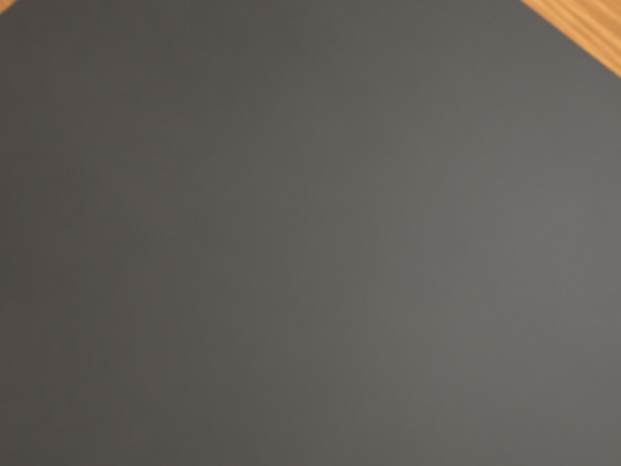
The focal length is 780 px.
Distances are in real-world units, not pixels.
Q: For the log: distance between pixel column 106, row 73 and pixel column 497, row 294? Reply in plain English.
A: I get 15.1 centimeters.
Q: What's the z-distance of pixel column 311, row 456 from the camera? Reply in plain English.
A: Its depth is about 22.7 centimeters.
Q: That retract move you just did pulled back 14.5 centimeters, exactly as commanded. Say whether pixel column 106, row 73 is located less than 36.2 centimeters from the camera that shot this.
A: yep
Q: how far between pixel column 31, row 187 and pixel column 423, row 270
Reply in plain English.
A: Roughly 13.2 centimeters.
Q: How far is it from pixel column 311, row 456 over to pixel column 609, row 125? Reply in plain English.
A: That's roughly 14.2 centimeters.
